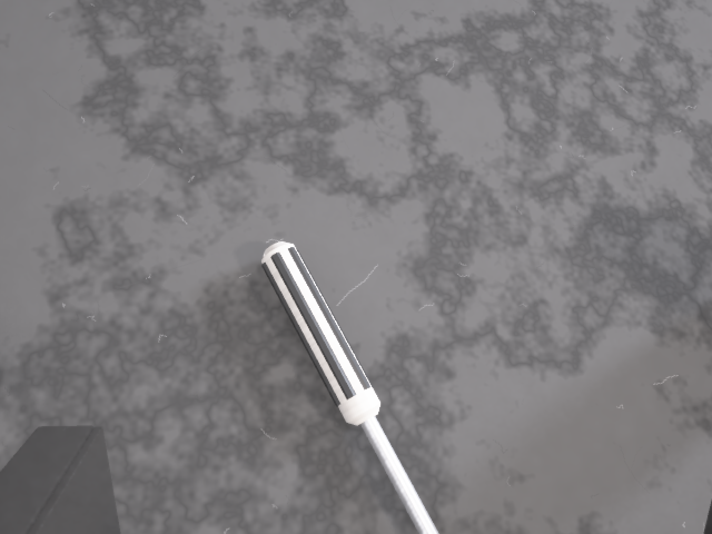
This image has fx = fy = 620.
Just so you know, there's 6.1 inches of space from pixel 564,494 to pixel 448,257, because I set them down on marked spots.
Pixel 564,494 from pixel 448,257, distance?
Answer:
6.1 inches, going by the figure you gave.
